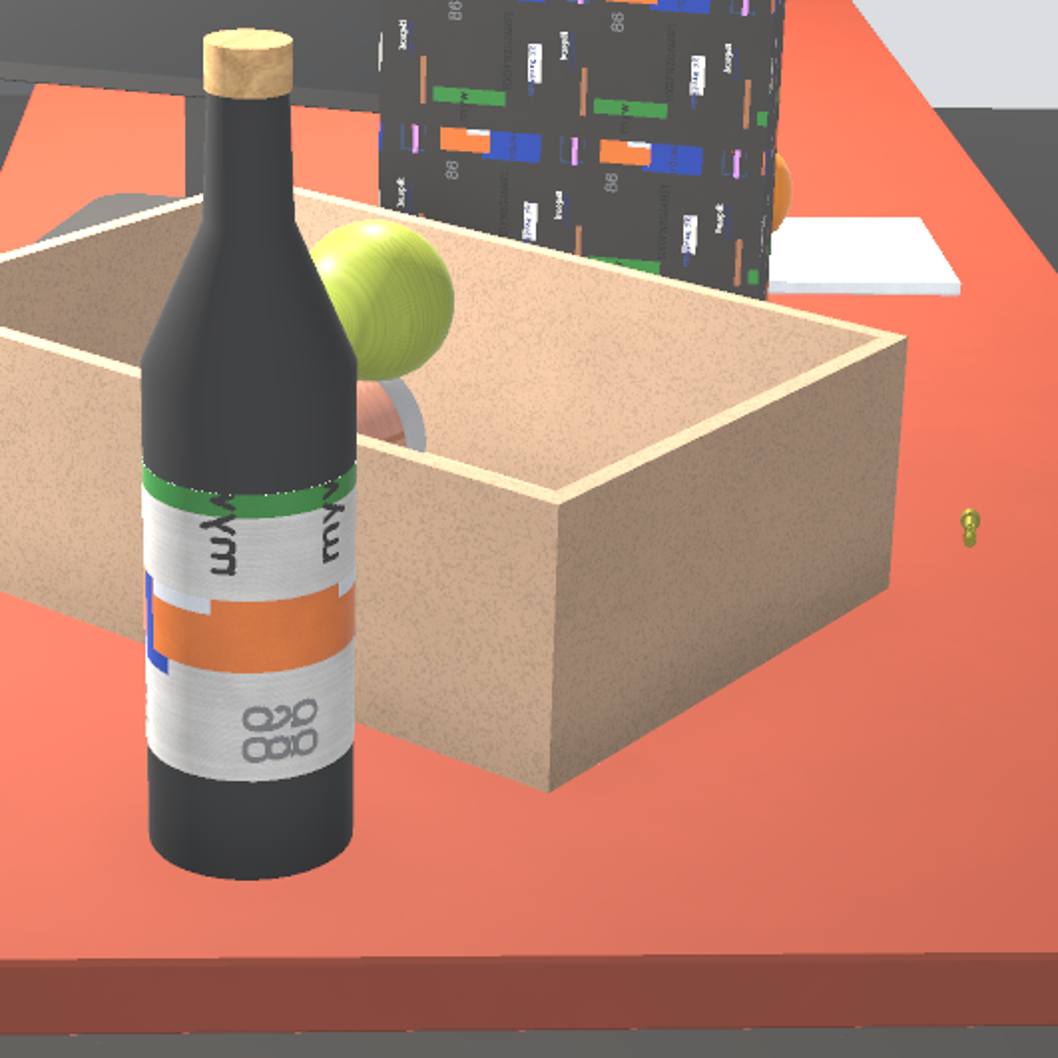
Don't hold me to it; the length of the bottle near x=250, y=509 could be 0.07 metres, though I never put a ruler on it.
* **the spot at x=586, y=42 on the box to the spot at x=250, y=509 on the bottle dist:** 0.47 metres
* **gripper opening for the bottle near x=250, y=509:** 0.074 metres
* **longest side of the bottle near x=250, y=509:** 0.306 metres
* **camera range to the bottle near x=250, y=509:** 1.02 metres
